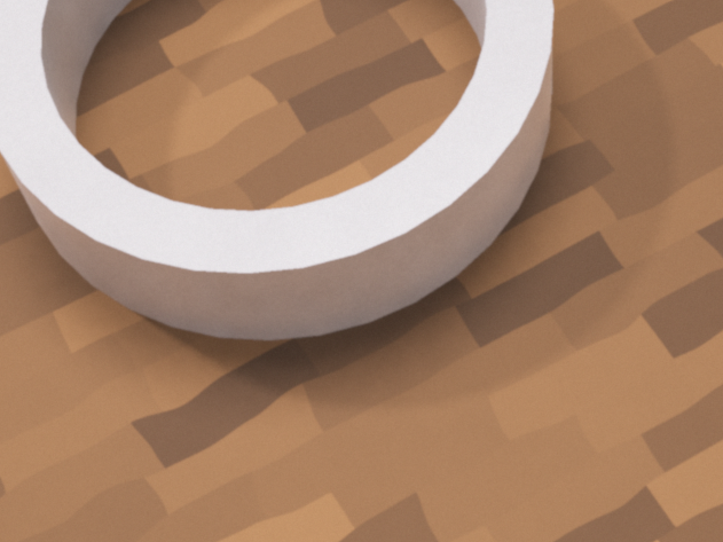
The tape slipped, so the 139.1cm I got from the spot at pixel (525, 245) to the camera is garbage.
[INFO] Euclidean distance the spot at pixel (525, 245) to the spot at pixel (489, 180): 2.1cm
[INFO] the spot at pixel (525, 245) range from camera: 28.4cm
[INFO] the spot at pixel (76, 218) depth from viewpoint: 26.6cm
